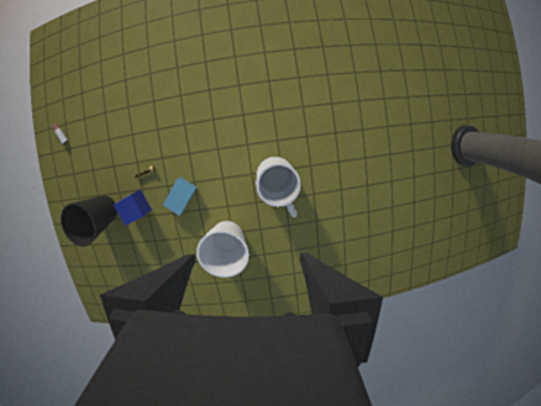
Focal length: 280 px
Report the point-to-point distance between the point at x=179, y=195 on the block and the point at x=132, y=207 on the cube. 9.3 centimetres
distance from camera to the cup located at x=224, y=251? 53.5 centimetres
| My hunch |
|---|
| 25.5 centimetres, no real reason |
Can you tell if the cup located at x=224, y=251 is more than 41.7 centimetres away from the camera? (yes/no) yes
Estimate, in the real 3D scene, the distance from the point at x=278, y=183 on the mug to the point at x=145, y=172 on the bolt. 25.4 centimetres
